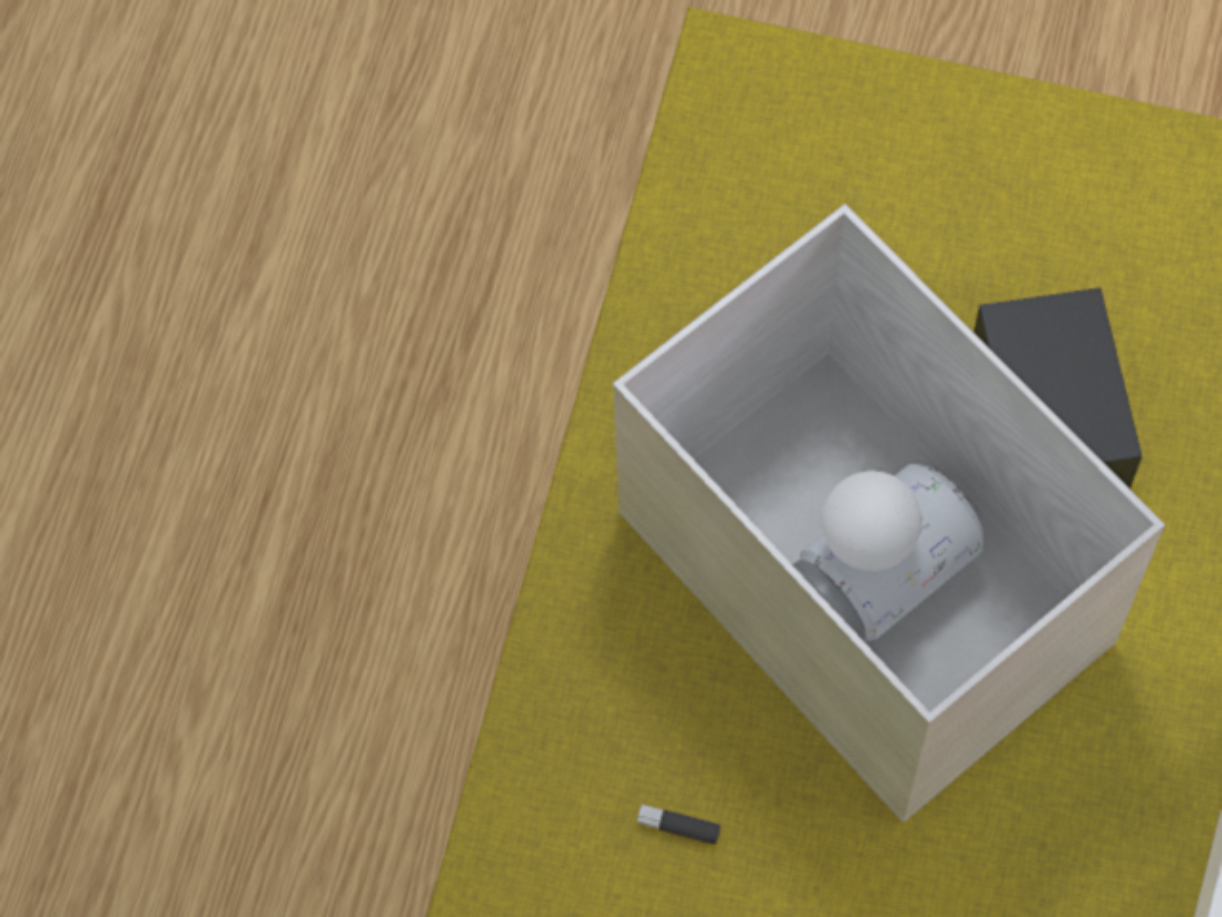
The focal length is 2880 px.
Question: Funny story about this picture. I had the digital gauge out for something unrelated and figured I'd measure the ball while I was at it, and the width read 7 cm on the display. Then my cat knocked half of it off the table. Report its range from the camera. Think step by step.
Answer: Real size = 7.0 cm (from the question)
Edges: (821, 521), (921, 521)
Size in the image = 921 − 821 = 100 px
Distance = focal length × real size / size in the image = 2880 × 7.0 / 100 = 201.6 cm
